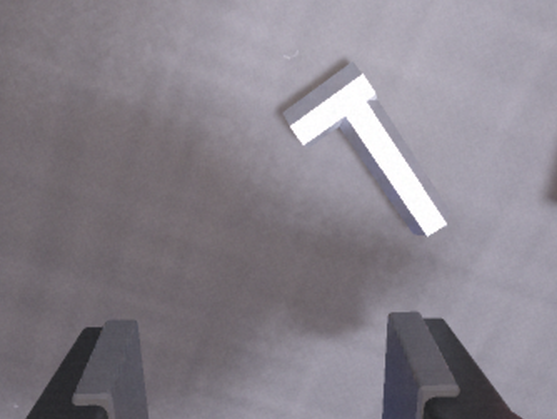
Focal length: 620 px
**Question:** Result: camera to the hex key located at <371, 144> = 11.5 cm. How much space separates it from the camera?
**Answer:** 11.5 cm

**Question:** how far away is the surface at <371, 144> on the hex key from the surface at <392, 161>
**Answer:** 0.5 cm

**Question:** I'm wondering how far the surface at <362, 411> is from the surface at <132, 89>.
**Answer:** 8.9 cm

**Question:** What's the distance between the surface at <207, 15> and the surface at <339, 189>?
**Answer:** 4.1 cm

